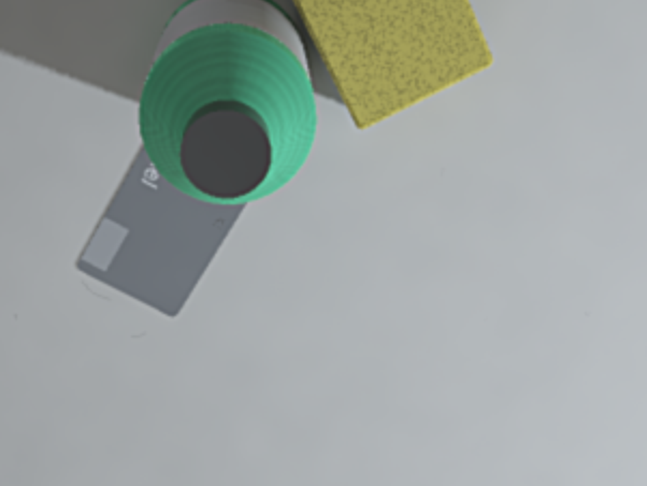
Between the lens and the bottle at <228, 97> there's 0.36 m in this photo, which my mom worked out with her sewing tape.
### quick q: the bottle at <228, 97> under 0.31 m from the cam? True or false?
False

